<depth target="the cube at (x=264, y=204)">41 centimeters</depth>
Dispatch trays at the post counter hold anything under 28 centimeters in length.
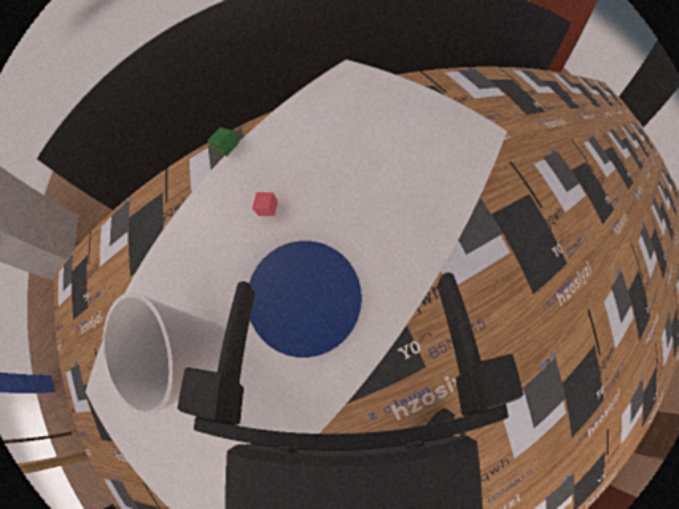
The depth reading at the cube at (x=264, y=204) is 41 centimeters.
